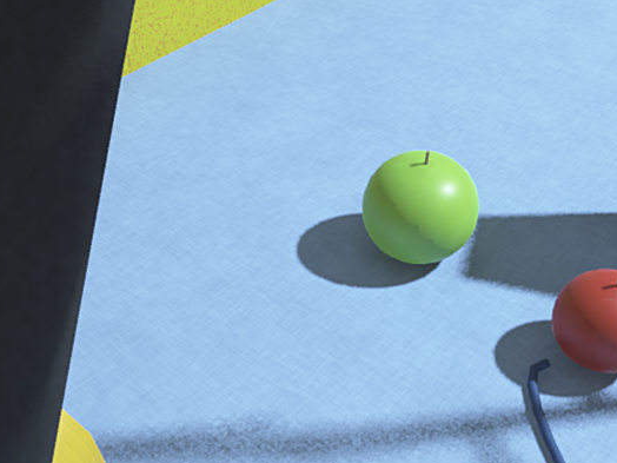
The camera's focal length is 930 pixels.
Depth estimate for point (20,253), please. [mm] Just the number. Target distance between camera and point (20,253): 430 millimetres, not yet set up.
171
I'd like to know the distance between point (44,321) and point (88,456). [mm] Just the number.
143
